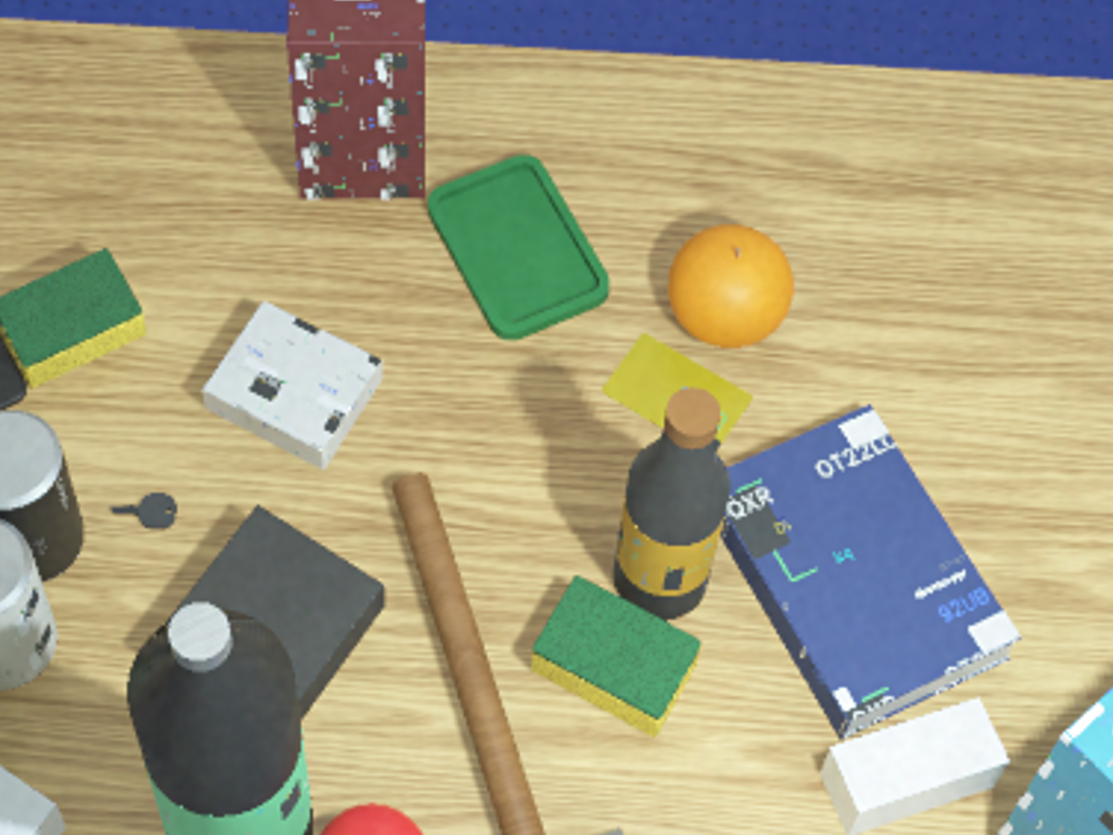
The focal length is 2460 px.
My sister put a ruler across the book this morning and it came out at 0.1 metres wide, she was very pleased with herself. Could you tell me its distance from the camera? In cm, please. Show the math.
Actual size = 10.0 cm (as stated)
Opposite edges: (772, 619), (942, 519)
Apparent size = √((942 - 772)² + (619 - 519)²) = 197 px
Distance from the camera = focal length · actual size / apparent size = 2460 · 10.0 / 197 = 124.9 cm
